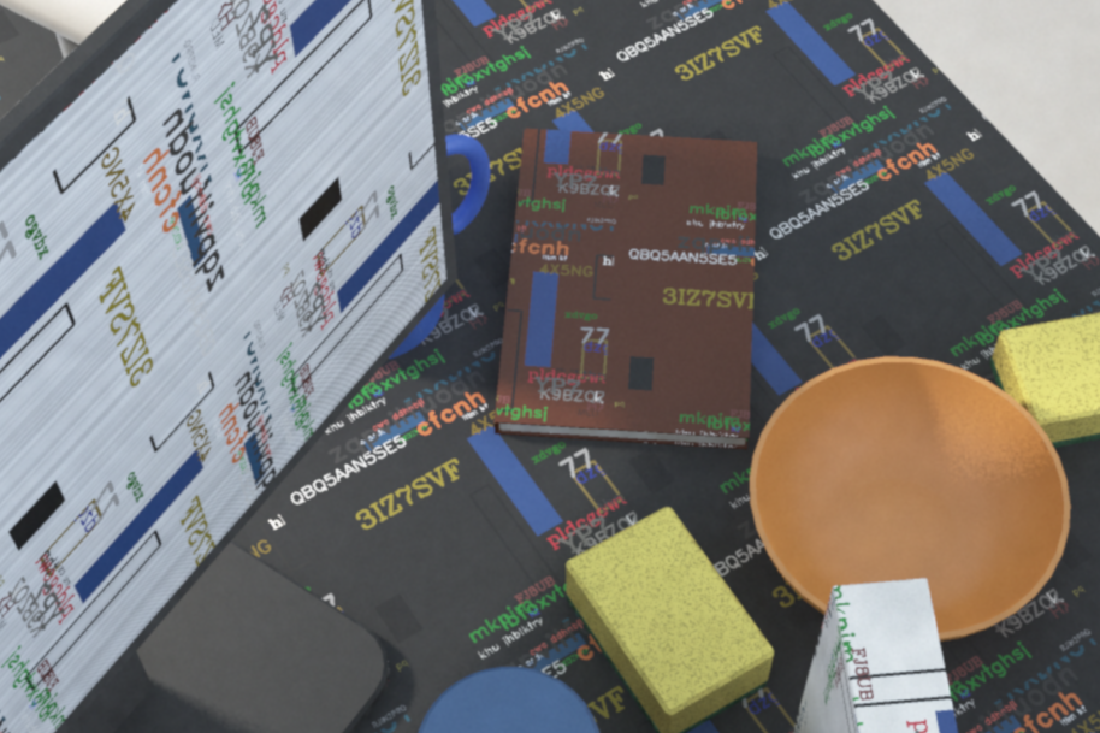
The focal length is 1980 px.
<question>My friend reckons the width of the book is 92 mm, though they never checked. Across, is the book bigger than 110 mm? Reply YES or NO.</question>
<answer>YES.</answer>
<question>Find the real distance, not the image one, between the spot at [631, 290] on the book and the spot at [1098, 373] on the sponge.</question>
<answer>I get 246 mm.</answer>
